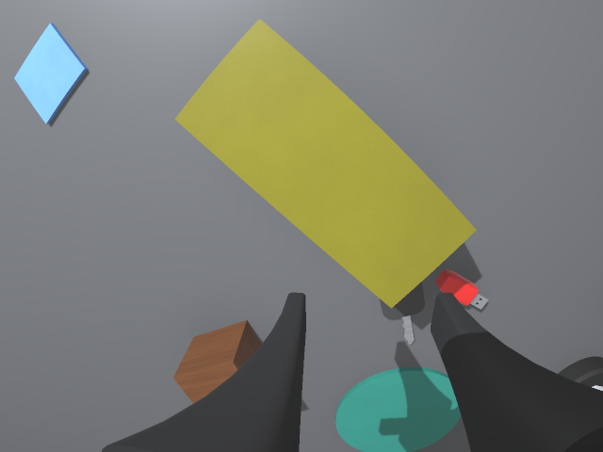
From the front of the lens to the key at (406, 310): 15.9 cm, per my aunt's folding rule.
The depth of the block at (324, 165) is 9.9 cm.
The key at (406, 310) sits 15.9 cm from the camera.
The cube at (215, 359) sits 14.6 cm from the camera.
